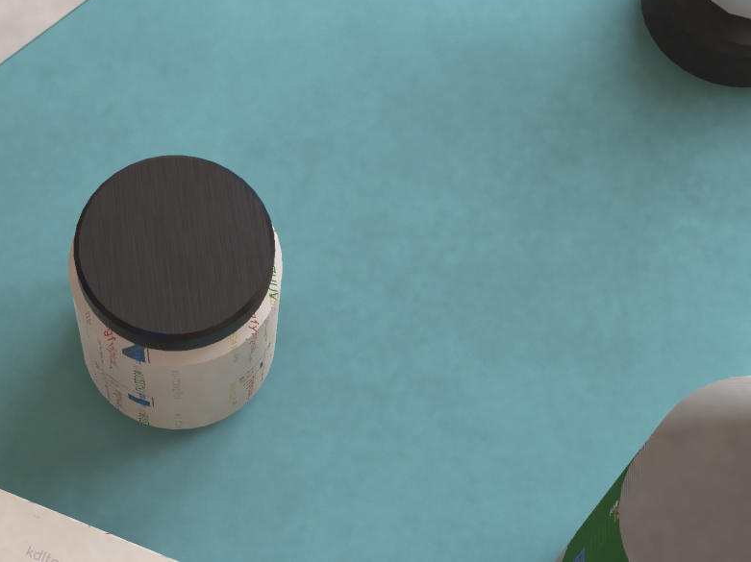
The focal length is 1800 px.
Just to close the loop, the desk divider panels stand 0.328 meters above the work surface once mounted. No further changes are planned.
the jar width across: 0.079 meters.
